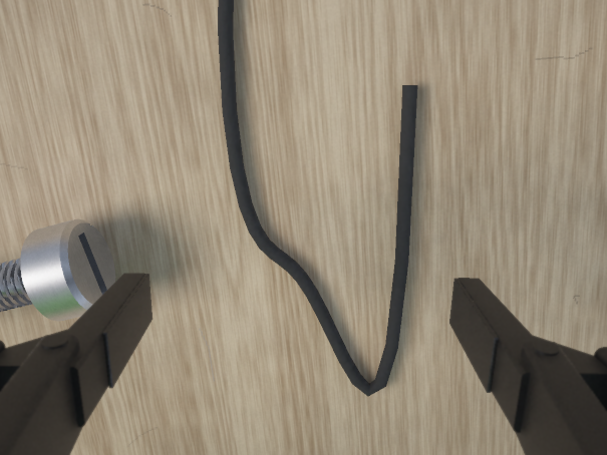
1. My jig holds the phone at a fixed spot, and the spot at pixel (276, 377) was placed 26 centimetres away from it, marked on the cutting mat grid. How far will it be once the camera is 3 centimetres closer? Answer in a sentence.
That would be 23 centimetres.
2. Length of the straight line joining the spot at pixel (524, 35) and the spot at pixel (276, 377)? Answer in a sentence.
I get 18.4 centimetres.
